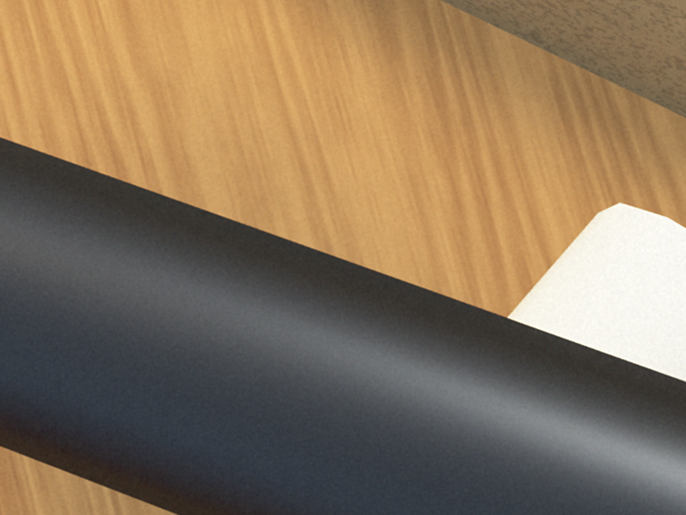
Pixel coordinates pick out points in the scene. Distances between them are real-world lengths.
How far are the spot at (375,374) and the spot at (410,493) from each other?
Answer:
around 1.2 in
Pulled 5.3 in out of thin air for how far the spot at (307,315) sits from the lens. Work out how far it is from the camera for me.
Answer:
around 27.3 in
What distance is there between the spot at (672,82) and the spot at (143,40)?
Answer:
around 7.5 in
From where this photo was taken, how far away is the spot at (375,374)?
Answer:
around 26.9 in
